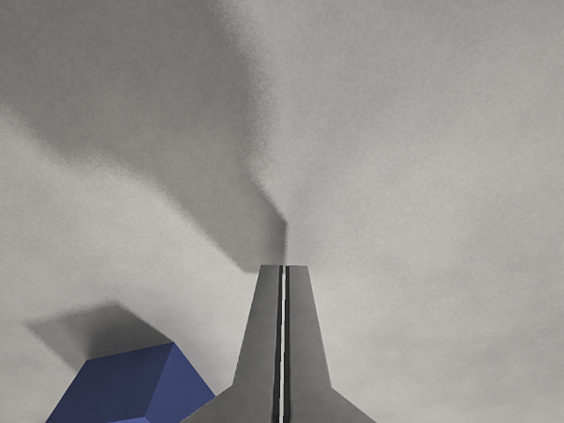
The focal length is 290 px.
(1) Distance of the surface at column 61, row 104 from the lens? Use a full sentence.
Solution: The depth of the surface at column 61, row 104 is 0.067 m.
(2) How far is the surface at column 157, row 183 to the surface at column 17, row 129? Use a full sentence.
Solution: The surface at column 157, row 183 and the surface at column 17, row 129 are 0.034 m apart.
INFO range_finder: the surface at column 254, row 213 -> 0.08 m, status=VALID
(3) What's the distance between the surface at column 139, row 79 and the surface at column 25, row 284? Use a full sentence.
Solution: Going straight from the surface at column 139, row 79 to the surface at column 25, row 284 covers 0.081 m.
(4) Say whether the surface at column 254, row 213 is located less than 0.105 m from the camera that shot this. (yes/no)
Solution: Yes.
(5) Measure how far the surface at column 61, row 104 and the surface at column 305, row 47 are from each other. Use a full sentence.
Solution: The direct distance between the surface at column 61, row 104 and the surface at column 305, row 47 works out to 0.058 m.
